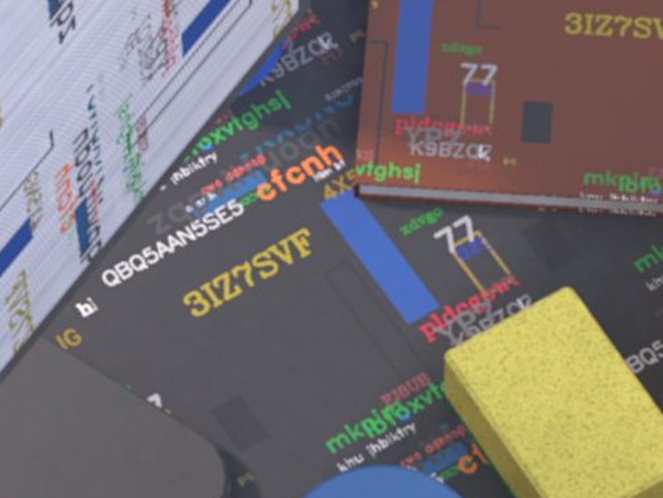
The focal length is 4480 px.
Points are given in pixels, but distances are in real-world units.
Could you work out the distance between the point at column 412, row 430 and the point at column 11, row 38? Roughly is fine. ~0.3 m.
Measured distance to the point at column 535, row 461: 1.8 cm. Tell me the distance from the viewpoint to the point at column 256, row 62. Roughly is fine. ~1.8 m.
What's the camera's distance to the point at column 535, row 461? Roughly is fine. It looks closer to 1.8 m, so I'd double-check that 1.8 cm.
